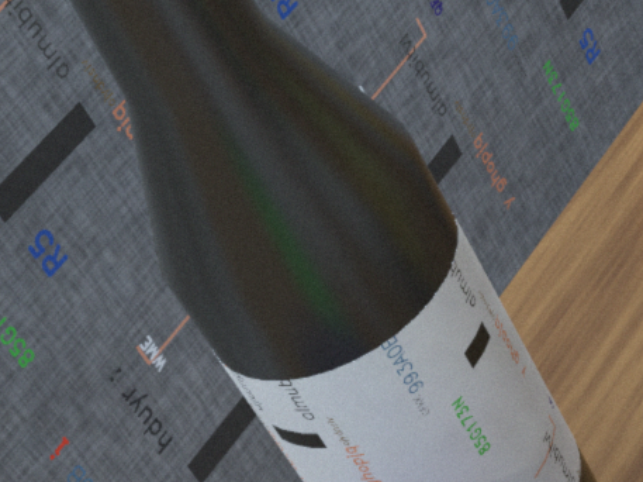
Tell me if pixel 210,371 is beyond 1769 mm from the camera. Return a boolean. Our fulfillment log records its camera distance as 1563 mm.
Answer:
false
